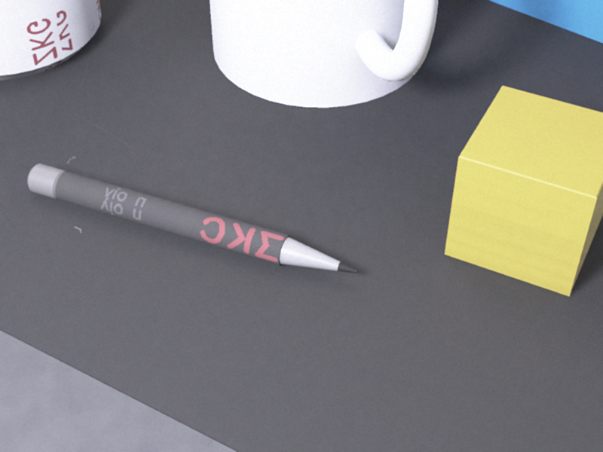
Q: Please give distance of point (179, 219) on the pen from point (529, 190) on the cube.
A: 10.3 centimeters
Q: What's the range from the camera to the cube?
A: 25.9 centimeters
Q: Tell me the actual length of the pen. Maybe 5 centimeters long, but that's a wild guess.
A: 11 centimeters
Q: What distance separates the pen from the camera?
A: 28.8 centimeters
